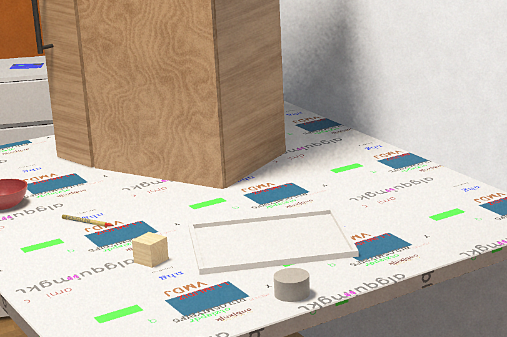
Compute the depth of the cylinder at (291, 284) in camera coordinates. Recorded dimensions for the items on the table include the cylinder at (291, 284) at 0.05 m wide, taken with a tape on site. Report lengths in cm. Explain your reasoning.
True span: about 5.0 cm (as stated)
Edges: (273, 285), (309, 284)
Apparent span = sqrt((309 - 273)^2 + (285 - 284)^2) = 36 px
Focal length: about 1070 px
Depth = focal length * true span / apparent span = 1070 * 5.0 / 36 = 148.6 cm
